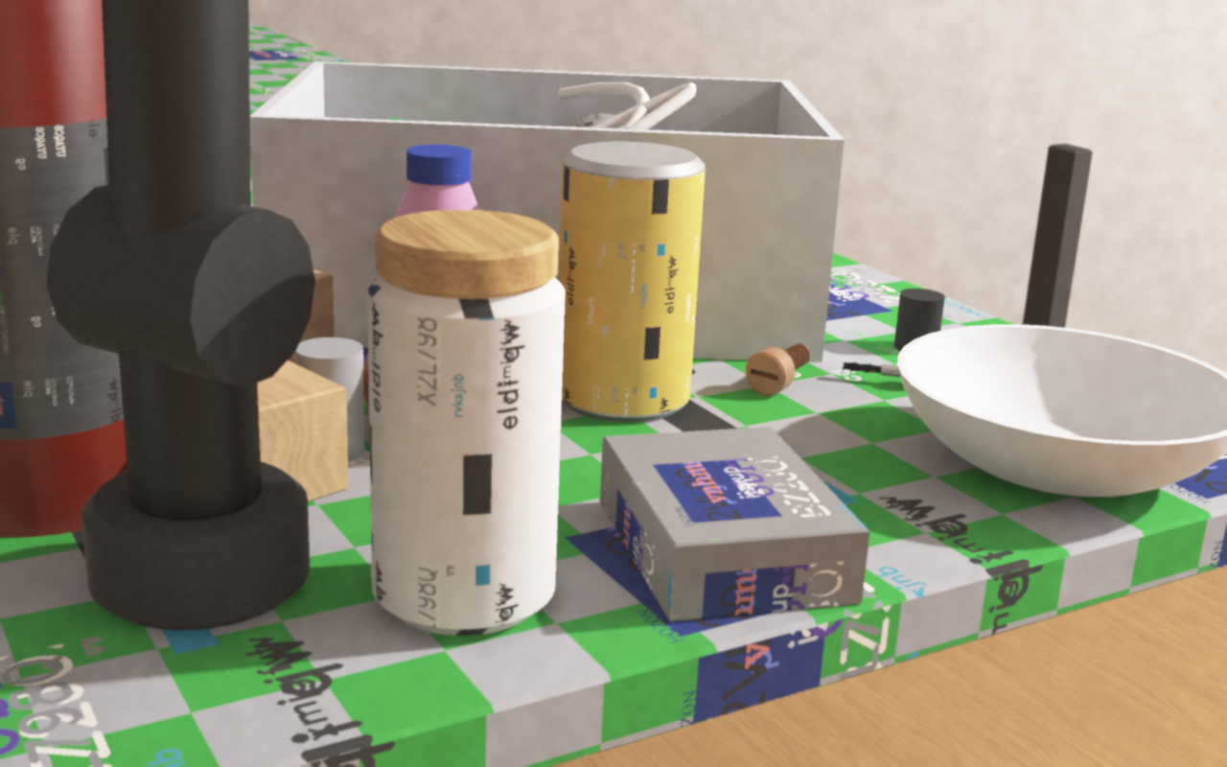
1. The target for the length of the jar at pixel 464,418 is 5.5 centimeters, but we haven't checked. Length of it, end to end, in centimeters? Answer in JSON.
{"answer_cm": 14.3}
